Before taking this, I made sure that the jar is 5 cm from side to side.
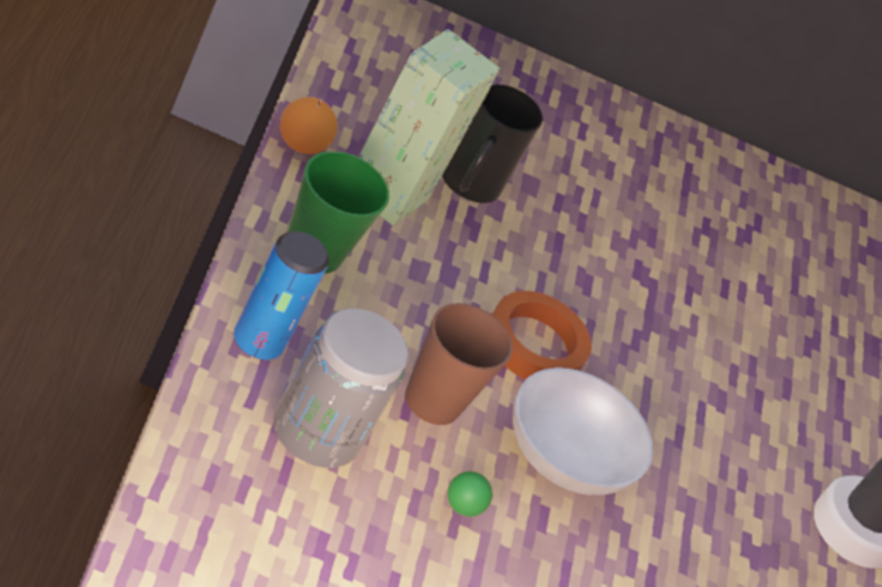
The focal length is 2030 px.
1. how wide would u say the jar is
5 cm
